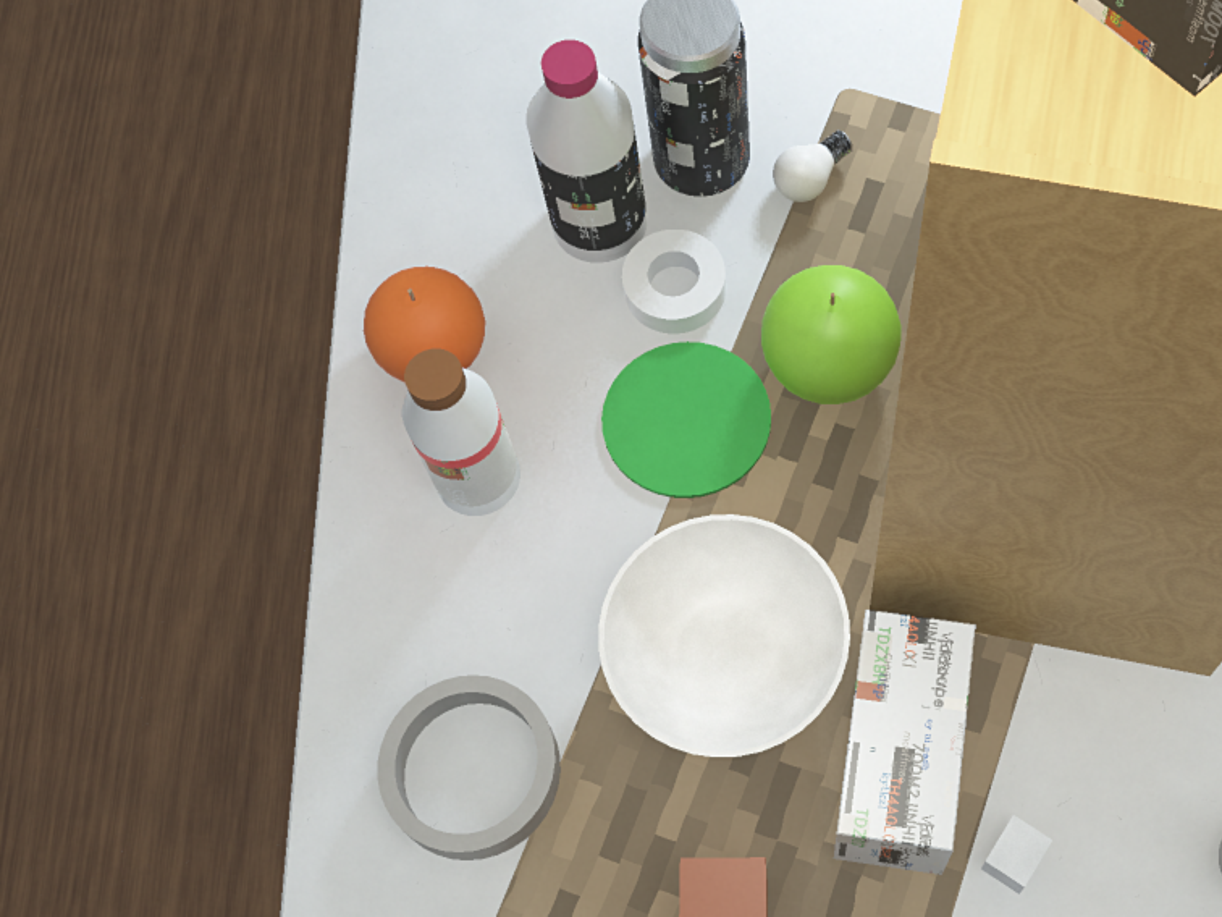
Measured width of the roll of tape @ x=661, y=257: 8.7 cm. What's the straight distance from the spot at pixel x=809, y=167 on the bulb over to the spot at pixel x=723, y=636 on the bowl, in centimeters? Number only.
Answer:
41.7
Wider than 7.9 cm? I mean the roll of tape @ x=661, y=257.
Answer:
Yep
